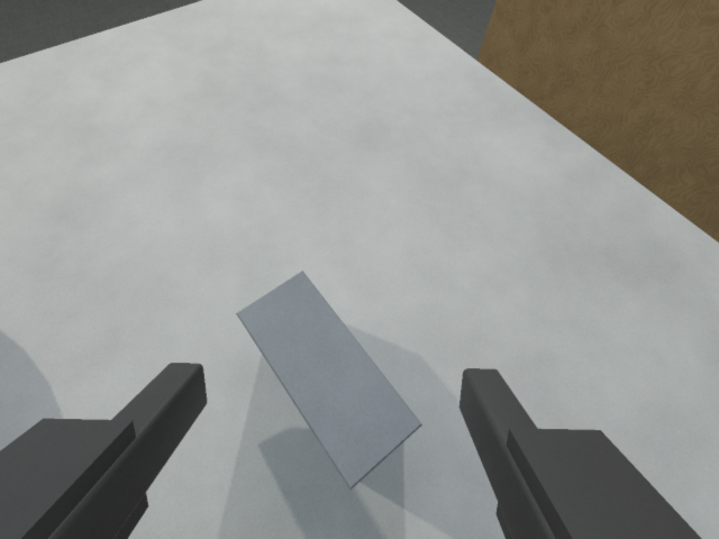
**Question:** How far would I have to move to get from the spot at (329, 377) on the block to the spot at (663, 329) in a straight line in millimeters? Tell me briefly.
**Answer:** They're about 172mm apart.

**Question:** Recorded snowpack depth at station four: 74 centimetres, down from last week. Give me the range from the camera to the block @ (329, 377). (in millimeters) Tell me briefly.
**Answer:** The block @ (329, 377) sits about 115mm away.

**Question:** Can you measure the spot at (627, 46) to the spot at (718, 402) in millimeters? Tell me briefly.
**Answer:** About 449mm.

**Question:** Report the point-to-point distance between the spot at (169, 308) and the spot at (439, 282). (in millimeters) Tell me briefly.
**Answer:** approx 138mm

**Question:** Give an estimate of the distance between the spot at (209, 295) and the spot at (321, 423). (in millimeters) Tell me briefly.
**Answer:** It comes to 99mm.

